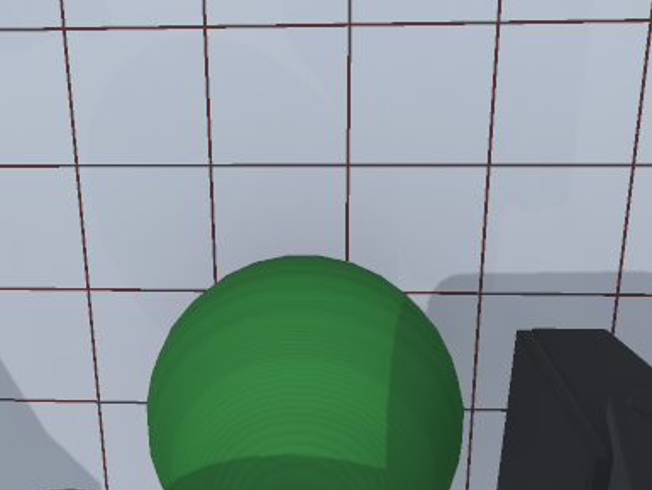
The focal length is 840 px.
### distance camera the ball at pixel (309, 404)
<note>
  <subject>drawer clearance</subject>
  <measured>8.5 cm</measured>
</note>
9 cm

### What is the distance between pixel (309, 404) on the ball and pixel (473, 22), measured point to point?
5.5 cm

